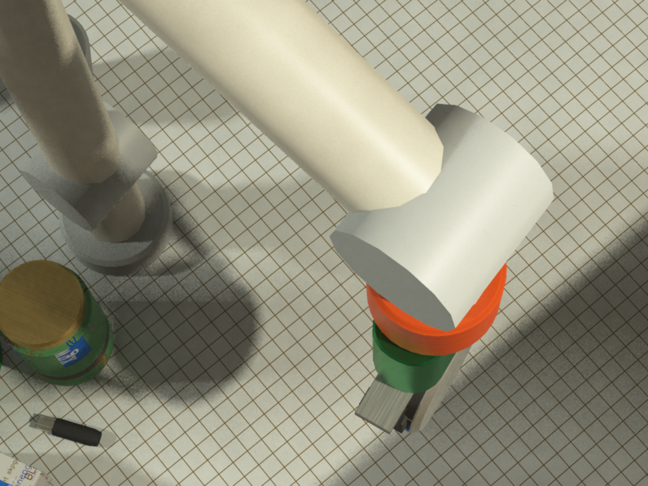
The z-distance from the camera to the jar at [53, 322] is 43.1 inches.
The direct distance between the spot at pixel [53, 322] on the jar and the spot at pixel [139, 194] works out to 5.8 inches.
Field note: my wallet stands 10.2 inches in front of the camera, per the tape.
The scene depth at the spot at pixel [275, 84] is 24.2 inches.
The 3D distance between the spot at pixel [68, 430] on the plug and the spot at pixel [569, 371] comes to 16.3 inches.
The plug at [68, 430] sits 47.1 inches from the camera.
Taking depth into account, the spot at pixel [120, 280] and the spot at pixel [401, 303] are 23.6 inches apart.
